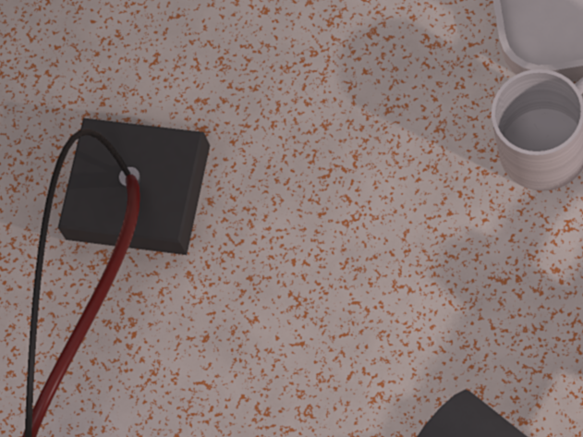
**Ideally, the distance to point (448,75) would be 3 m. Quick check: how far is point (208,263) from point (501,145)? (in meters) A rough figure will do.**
0.3 m

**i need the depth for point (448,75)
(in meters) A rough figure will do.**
2.1 m

